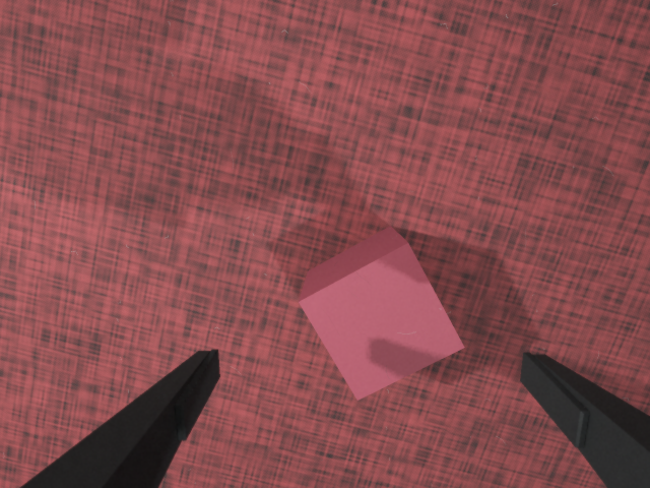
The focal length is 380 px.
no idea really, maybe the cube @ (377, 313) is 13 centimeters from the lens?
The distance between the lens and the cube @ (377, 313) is 17.4 centimeters.
